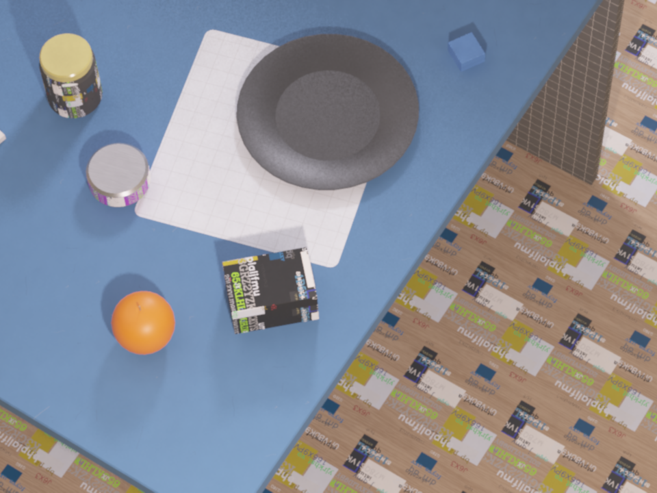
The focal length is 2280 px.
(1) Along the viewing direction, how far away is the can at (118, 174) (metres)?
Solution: 3.08
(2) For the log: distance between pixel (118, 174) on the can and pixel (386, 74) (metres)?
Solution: 0.4
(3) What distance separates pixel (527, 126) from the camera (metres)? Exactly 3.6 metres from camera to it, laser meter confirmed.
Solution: 3.6
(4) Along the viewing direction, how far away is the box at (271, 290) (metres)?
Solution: 2.83
